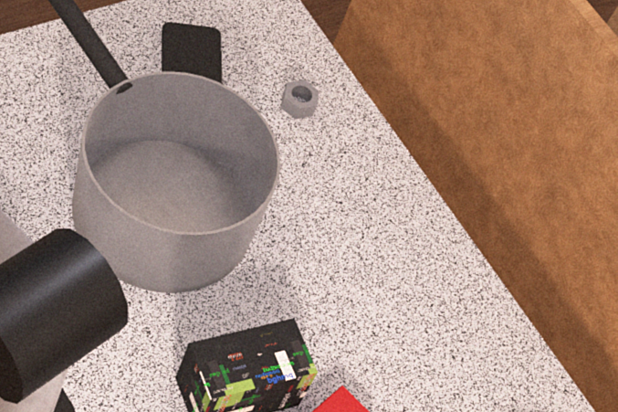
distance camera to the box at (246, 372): 123 cm
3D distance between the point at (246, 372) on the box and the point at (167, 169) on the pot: 29 cm
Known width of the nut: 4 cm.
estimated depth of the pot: 139 cm
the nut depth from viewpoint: 149 cm
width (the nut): 4 cm
